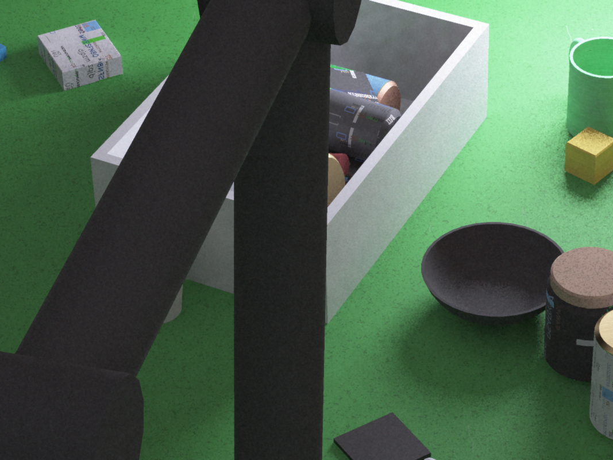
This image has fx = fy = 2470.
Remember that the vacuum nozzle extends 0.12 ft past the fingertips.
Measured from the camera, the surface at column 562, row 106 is 8.8 ft away.
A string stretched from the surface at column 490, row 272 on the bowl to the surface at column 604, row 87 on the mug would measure 0.8 ft.
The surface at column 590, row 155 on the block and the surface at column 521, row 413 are 1.2 ft apart.
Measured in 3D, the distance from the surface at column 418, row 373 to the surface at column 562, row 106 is 1.5 ft.
